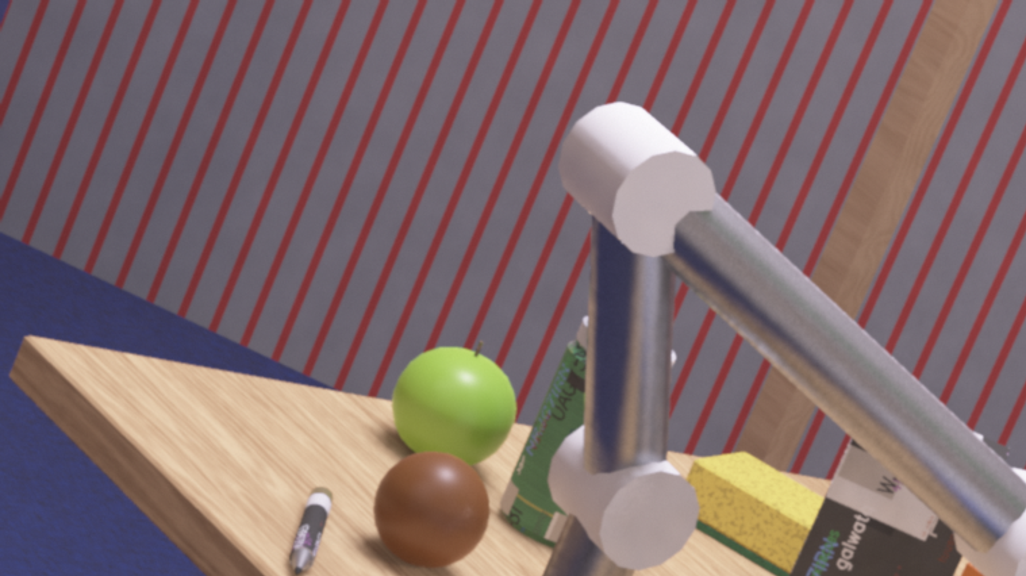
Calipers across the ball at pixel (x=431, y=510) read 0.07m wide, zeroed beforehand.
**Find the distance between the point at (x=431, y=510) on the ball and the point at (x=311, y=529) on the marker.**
approx. 0.08m

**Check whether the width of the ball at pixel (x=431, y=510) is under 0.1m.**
yes

